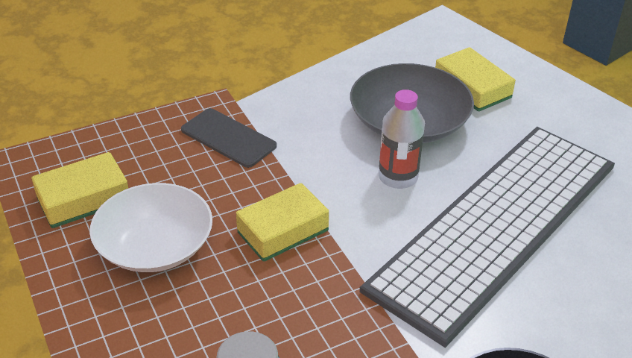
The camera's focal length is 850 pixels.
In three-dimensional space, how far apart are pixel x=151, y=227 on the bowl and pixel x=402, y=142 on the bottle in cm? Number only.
35.8
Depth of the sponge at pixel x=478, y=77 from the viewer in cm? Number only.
136.4
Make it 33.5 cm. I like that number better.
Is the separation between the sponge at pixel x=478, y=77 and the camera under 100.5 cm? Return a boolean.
False
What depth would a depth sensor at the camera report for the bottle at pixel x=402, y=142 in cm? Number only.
116.1
